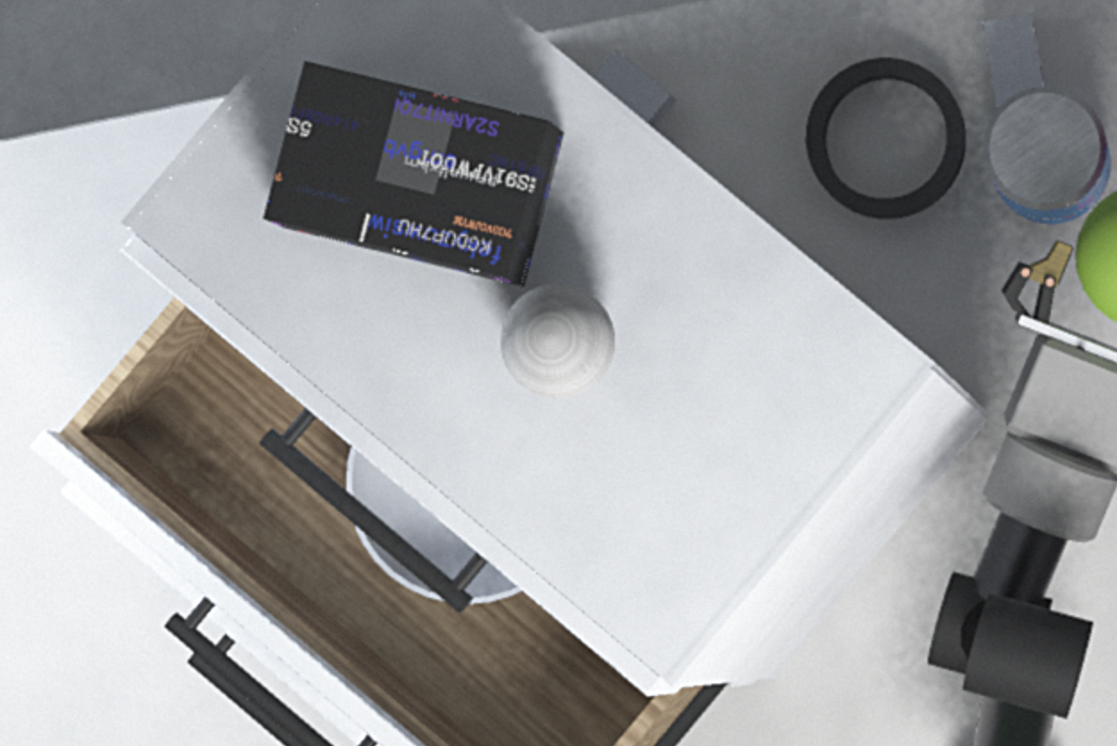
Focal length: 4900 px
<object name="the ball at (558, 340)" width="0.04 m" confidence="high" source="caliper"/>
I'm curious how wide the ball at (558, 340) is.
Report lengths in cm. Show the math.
Real size = 4.0 cm, as given
Answer: 4.0 cm
